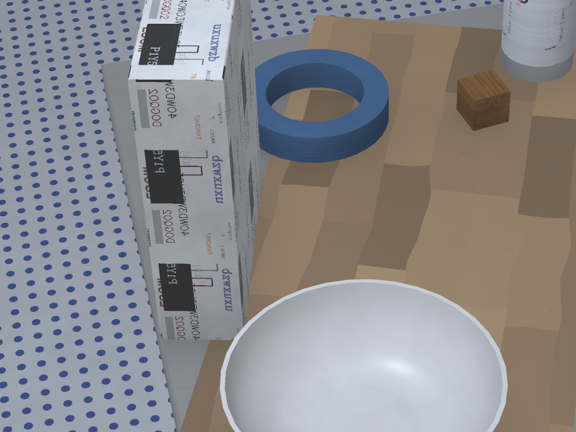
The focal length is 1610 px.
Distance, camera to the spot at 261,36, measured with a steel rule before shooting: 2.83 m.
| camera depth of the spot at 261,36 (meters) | 2.83 |
